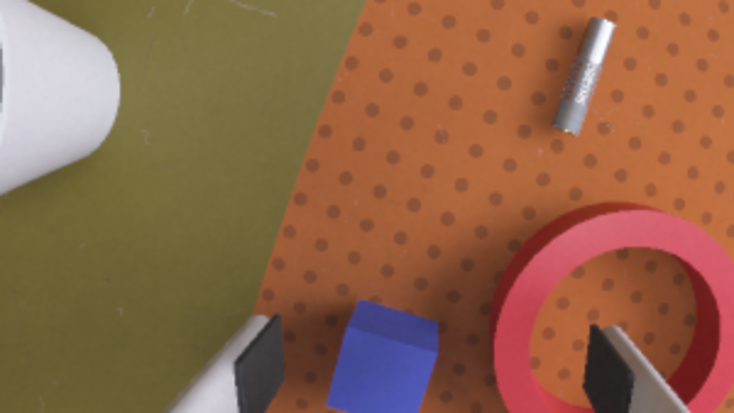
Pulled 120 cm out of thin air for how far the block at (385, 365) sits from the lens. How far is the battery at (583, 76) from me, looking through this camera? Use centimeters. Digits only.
19
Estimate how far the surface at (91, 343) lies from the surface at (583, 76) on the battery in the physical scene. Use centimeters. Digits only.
23.8
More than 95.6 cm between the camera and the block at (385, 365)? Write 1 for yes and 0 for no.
0
